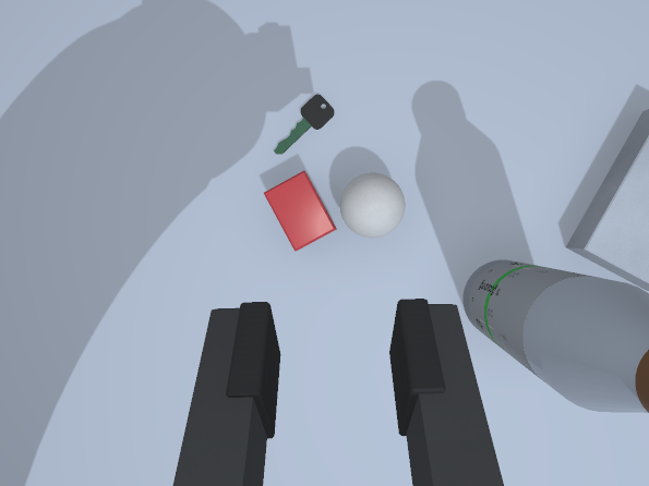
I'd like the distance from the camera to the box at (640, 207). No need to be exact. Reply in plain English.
The range from the camera to the box at (640, 207) is 0.27 m.
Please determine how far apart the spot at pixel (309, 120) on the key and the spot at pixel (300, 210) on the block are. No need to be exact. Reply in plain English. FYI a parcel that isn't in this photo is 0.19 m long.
The straight-line distance between the spot at pixel (309, 120) on the key and the spot at pixel (300, 210) on the block is 0.07 m.
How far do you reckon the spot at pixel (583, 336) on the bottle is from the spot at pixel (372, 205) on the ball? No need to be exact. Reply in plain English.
A string stretched from the spot at pixel (583, 336) on the bottle to the spot at pixel (372, 205) on the ball would measure 0.13 m.
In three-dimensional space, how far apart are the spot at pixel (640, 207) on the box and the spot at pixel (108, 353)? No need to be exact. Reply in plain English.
Measured point to point, the spot at pixel (640, 207) on the box and the spot at pixel (108, 353) are 0.38 m apart.
